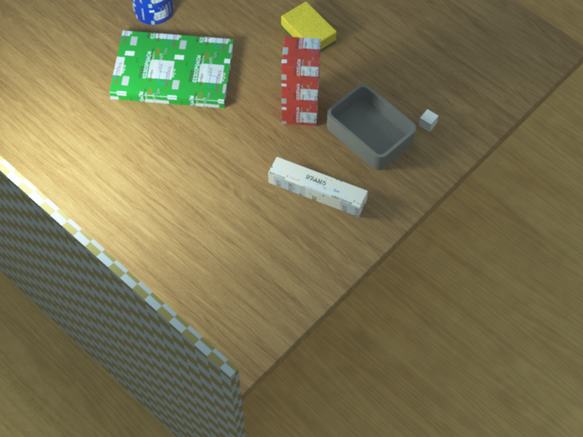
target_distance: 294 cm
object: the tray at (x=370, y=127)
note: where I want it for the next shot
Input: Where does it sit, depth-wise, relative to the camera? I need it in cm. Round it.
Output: about 230 cm
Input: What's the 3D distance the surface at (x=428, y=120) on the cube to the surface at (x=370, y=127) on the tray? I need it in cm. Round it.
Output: about 12 cm
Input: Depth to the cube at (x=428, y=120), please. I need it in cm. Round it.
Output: about 228 cm
